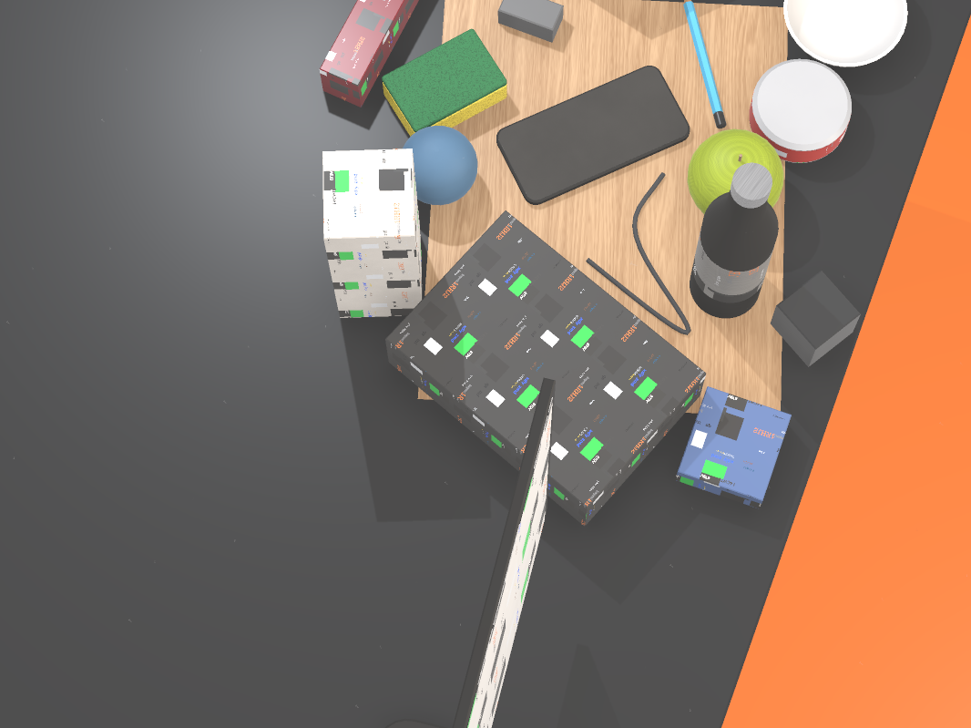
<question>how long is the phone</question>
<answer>0.5ft</answer>
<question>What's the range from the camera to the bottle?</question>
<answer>6ft</answer>
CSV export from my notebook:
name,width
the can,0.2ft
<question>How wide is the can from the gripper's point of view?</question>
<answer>0.2ft</answer>
